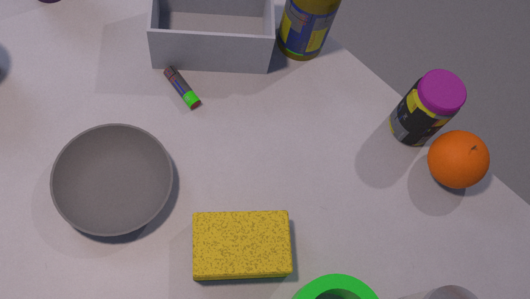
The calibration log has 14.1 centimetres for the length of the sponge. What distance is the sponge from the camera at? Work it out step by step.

True size ≈ 14.1 cm (your figure)
Endpoints: (192, 246), (290, 244)
Size in the image = √((290 - 192)² + (246 - 244)²) = 98 px
Focal length ≈ 480 px
Depth = focal length · true size / size in the image = 480 · 14.1 / 98 = 69.1 cm
